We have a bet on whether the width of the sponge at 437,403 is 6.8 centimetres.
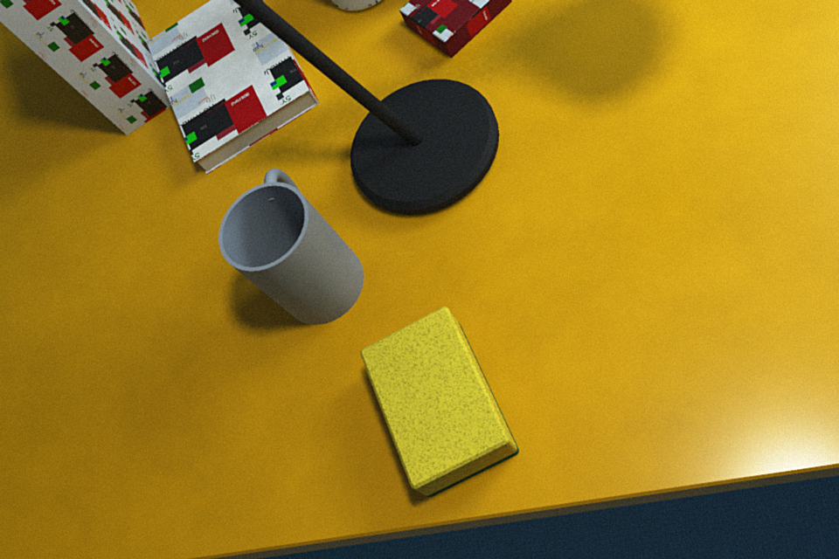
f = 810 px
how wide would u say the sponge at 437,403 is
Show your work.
Distance from the camera ≈ 55.5 cm
Opposite edges: (388, 425), (485, 379)
Apparent span = sqrt((485 - 388)^2 + (425 - 379)^2) = 107 px
Real span = distance from the camera * apparent span / focal length = 55.5 * 107 / 810 = 7.3 cm
